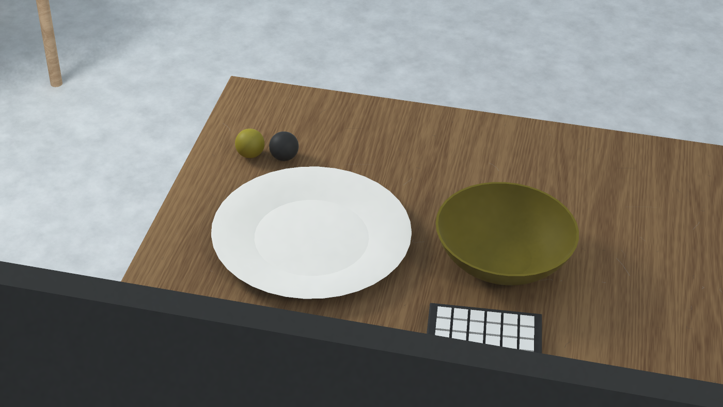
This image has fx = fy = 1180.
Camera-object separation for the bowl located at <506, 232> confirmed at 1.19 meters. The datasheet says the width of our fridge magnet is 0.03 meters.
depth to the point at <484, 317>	1.08 meters
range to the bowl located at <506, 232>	1.19 meters
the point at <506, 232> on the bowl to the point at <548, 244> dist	0.05 meters
